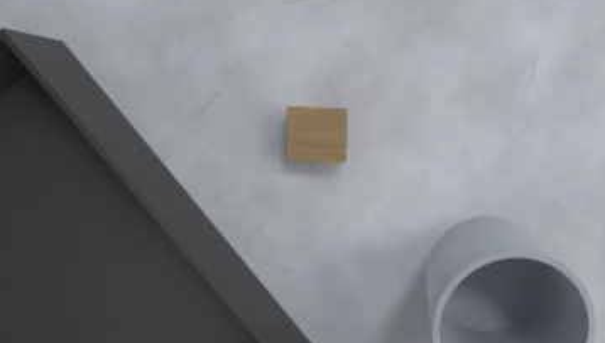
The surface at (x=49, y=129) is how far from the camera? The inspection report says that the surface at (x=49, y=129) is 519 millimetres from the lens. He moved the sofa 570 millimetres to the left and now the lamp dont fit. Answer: 519 millimetres
